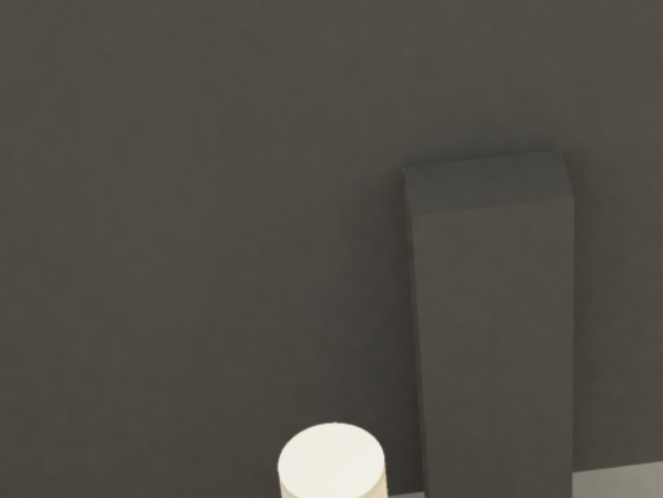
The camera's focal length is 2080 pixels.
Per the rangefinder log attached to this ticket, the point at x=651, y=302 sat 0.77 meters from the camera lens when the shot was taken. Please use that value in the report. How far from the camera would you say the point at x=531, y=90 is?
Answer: 0.695 meters
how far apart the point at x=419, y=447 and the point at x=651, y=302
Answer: 0.111 meters
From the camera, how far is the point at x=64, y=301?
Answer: 0.741 meters
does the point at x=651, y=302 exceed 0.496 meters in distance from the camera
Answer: Yep
